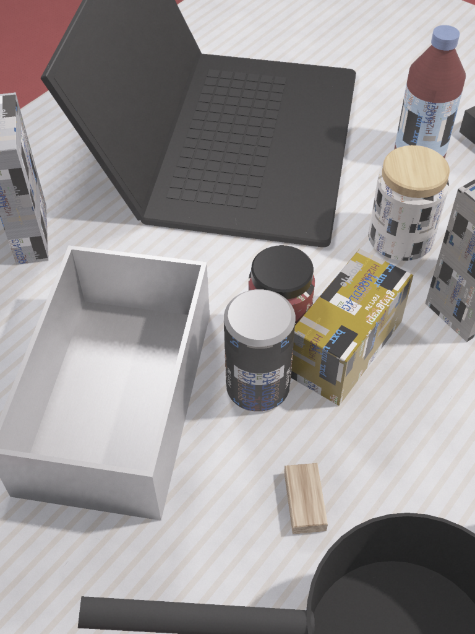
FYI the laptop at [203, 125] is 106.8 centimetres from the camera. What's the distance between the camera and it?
106.8 centimetres

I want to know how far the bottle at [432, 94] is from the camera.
93.6 centimetres

